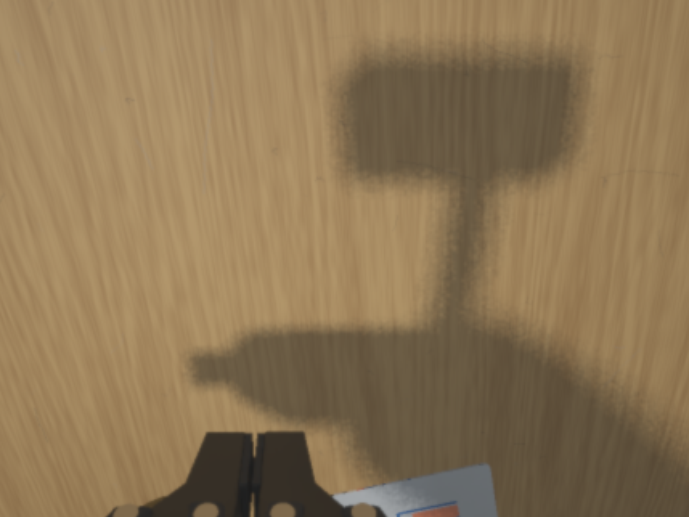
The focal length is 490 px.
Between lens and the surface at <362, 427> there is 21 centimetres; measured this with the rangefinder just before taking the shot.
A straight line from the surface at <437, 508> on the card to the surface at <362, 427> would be 5.9 centimetres long.
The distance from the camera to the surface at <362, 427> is 21 centimetres.
